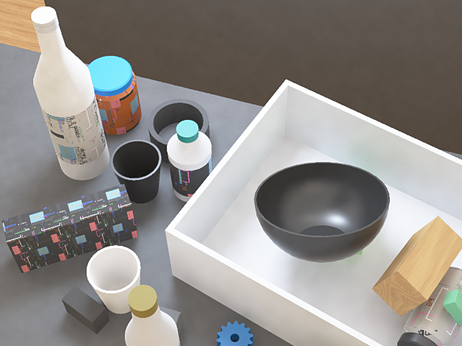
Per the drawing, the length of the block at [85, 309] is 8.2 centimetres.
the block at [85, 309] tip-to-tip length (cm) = 8.2
